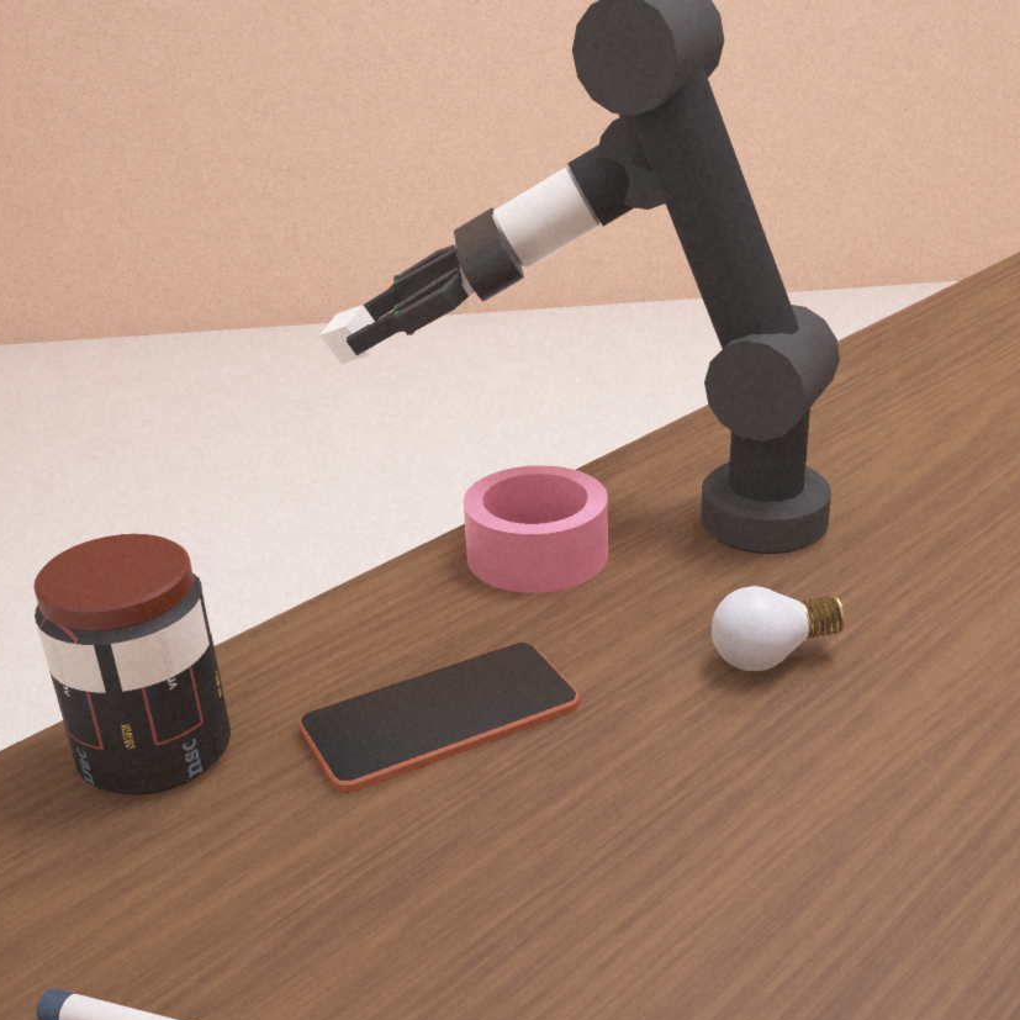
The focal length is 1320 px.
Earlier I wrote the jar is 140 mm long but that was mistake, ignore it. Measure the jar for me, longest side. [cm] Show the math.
Distance ≈ 73.8 cm
Endpoints: (105, 536), (156, 792)
Apparent size = √((156 - 105)² + (792 - 536)²) = 261 px
Actual size = distance × apparent size / focal length = 73.8 × 261 / 1320 = 14.6 cm
